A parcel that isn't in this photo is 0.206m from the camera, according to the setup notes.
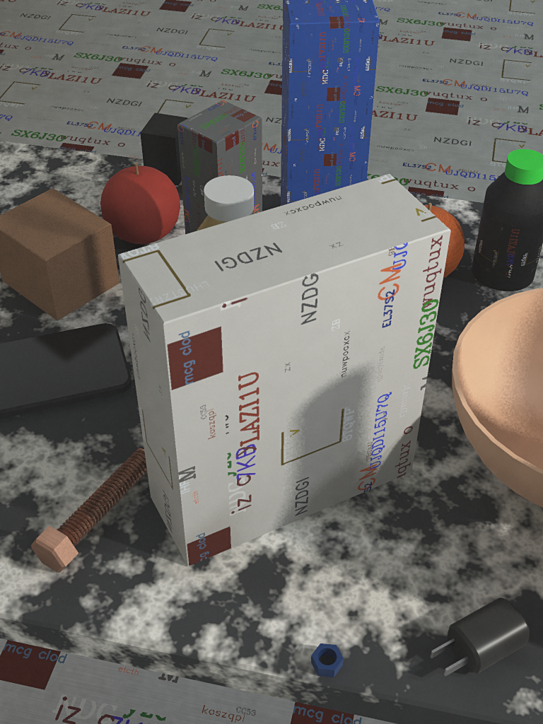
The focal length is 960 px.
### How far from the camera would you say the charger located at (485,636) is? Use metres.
0.544

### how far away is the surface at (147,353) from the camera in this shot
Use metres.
0.515

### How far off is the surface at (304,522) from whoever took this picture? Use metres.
0.632

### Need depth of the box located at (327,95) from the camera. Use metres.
0.742

